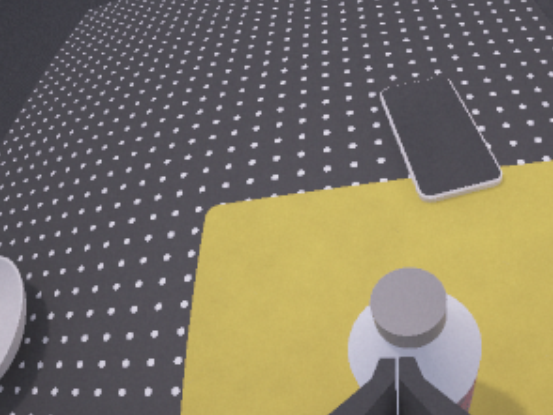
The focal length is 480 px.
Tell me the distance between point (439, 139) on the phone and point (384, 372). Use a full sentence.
Between point (439, 139) on the phone and point (384, 372), the distance is 32.5 centimeters.
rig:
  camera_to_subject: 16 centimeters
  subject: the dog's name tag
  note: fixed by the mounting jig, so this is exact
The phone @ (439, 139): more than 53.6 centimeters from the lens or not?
no
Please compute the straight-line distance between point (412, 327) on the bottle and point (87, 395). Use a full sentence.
Going straight from point (412, 327) on the bottle to point (87, 395) covers 31.4 centimeters.
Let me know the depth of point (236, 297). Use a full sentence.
Along the camera's viewing axis, point (236, 297) is 38.8 centimeters out.
